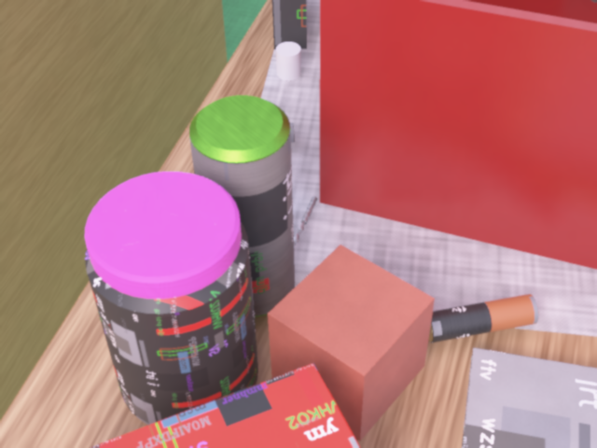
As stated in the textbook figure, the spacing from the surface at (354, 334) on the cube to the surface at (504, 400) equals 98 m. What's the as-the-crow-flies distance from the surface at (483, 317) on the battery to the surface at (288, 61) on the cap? 275 millimetres
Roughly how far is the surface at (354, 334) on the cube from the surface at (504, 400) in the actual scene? 98 m can't be right. It looks like about 98 millimetres.
